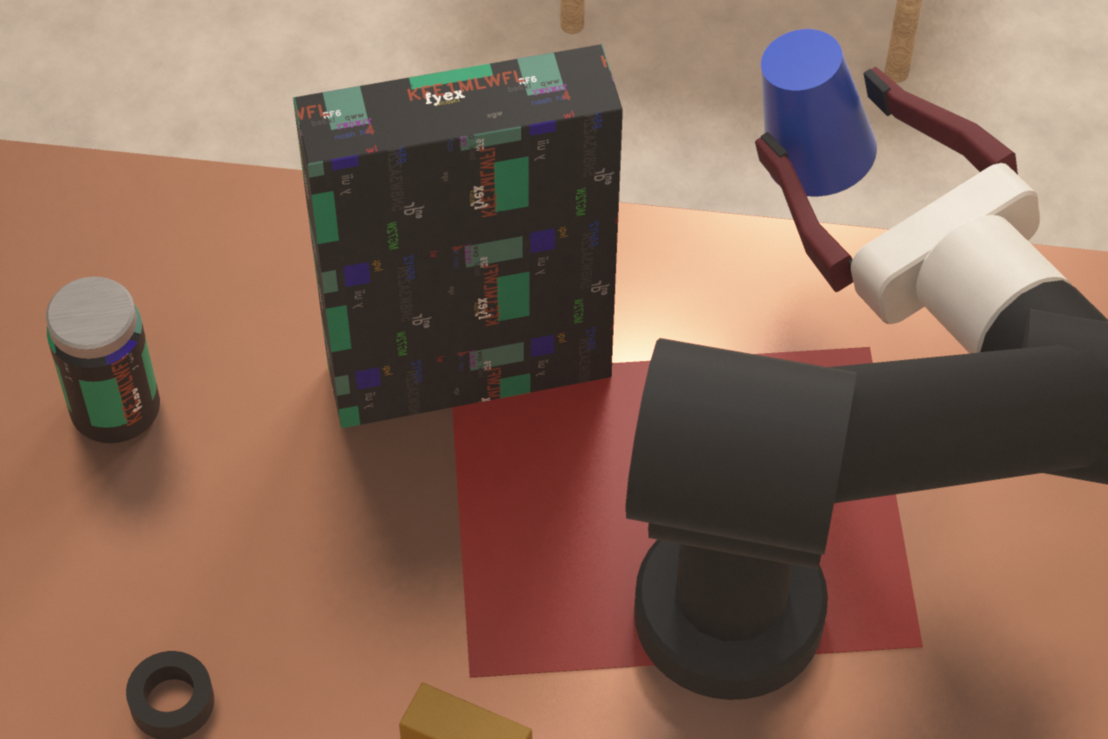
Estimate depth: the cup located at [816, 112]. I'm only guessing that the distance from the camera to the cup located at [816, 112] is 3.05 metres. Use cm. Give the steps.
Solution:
Physical size ≈ 6.5 cm
Endpoints: (765, 131), (858, 95)
Size in the image = √((858 − 765)² + (131 − 95)²) = 100 px
Focal length ≈ 2500 px
Depth = focal length × physical size ÷ size in the image = 2500 × 6.5 ÷ 100 = 162.5 cm
